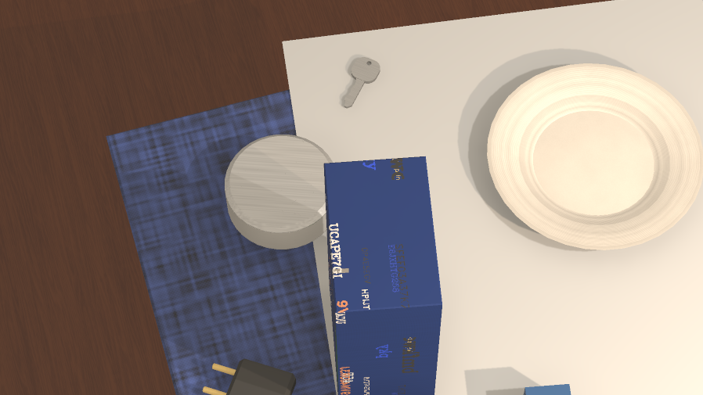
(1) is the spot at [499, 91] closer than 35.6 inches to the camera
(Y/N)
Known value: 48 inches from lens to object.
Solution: N
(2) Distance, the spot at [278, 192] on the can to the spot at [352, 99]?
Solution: 4.3 inches
